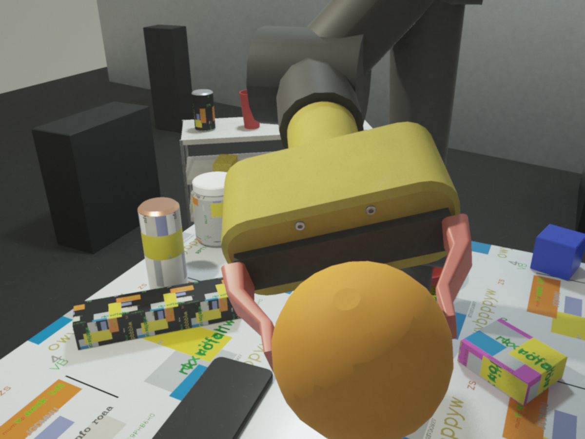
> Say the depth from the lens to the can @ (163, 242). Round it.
Close to 71 cm.
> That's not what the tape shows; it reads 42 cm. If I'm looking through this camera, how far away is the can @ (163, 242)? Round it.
That's 42 cm.
